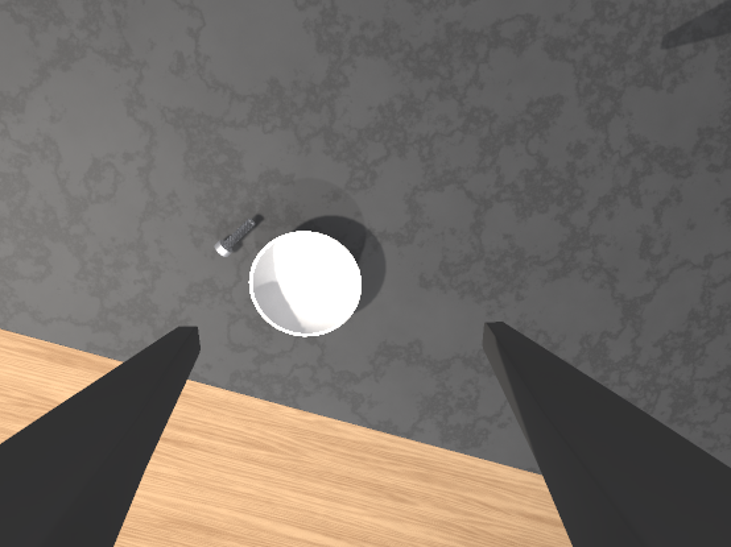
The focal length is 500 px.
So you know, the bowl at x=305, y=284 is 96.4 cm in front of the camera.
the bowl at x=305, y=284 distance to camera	96.4 cm
